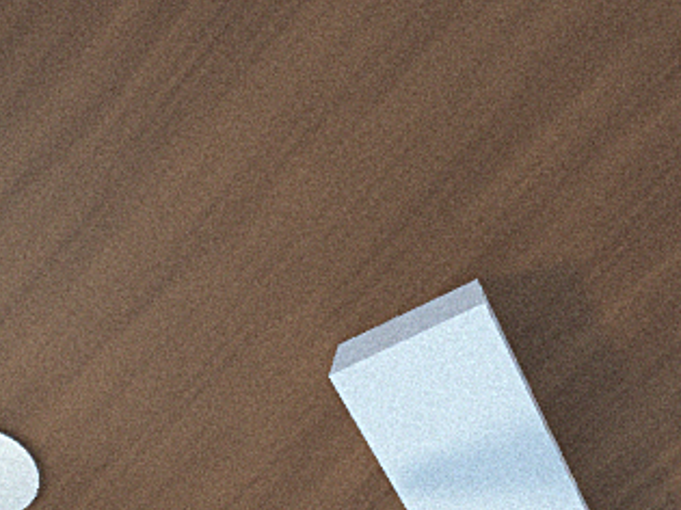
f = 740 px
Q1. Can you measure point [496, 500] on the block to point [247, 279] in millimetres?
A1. 80

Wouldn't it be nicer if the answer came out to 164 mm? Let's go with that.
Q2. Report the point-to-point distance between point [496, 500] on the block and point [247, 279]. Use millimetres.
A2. 80

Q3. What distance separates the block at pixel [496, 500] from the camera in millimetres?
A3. 168

